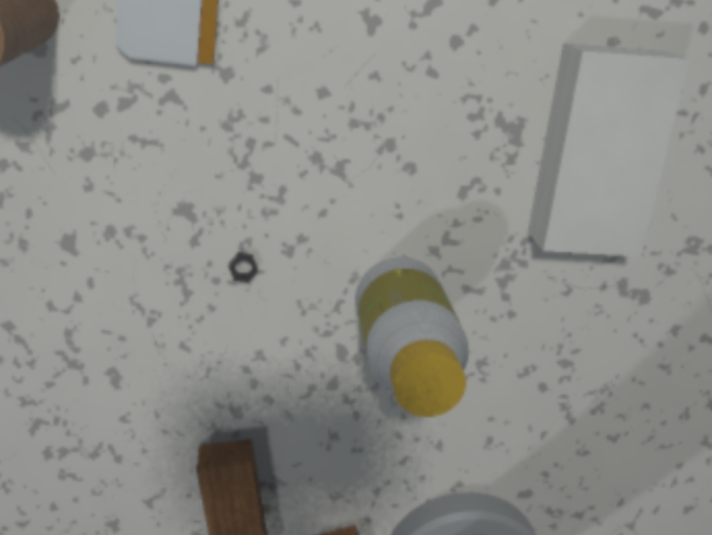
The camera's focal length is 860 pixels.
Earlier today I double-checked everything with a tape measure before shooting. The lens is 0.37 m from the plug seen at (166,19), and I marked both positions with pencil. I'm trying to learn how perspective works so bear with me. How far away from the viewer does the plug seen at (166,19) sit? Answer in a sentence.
You said it's 0.37 m.
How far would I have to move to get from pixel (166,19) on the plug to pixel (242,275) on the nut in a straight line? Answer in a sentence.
I get 0.125 m.
